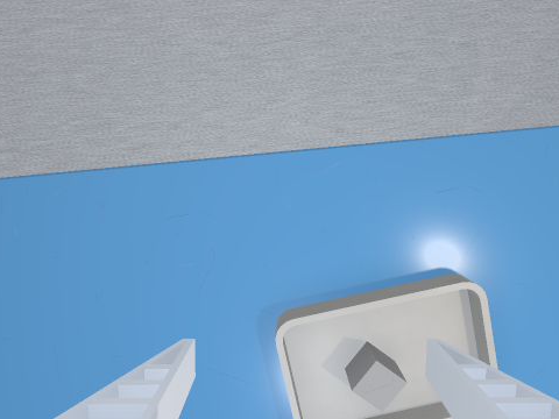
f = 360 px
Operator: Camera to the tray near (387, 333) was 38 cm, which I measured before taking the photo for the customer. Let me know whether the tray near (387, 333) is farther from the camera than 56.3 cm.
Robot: No.
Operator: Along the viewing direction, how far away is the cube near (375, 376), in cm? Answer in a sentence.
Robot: It's 34.5 cm away.
